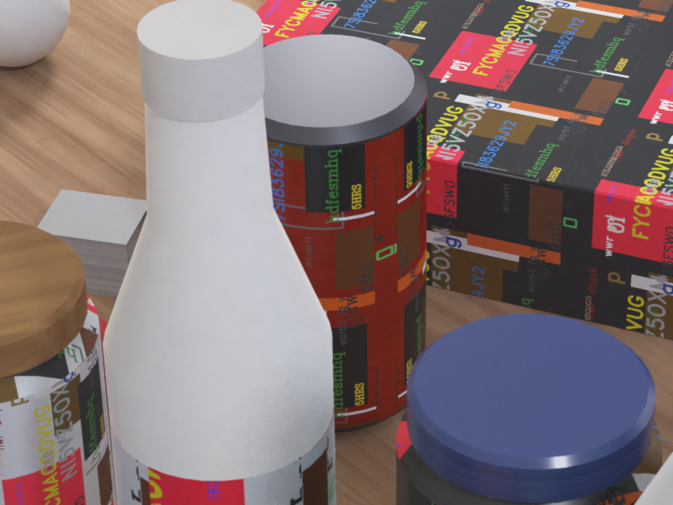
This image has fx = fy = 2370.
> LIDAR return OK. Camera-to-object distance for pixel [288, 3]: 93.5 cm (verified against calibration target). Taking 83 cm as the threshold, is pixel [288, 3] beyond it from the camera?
yes
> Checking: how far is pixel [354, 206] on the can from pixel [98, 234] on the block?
The vector from pixel [354, 206] on the can to pixel [98, 234] on the block has a length of 14.7 cm.
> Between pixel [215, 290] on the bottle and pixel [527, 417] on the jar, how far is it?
A string stretched from pixel [527, 417] on the jar to pixel [215, 290] on the bottle would measure 8.7 cm.
